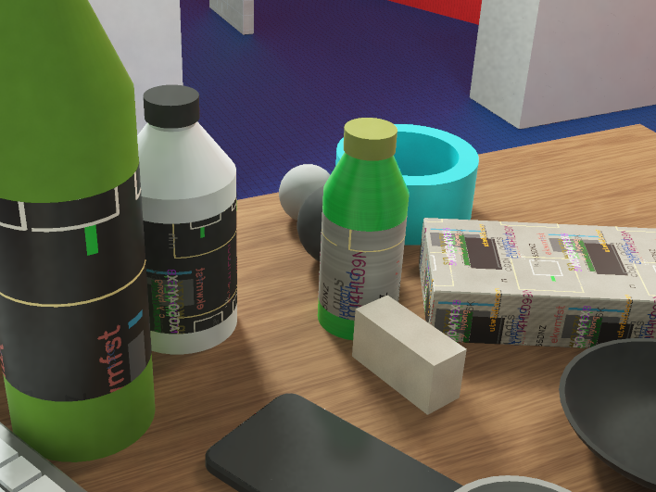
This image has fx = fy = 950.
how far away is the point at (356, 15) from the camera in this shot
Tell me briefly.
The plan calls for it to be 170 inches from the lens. The camera sees the point at (356, 15) at a depth of 122.8 inches.
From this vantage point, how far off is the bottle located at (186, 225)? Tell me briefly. In camera coordinates, the bottle located at (186, 225) has a depth of 20.4 inches.
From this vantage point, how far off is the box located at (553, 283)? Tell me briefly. The distance between the lens and the box located at (553, 283) is 22.8 inches.
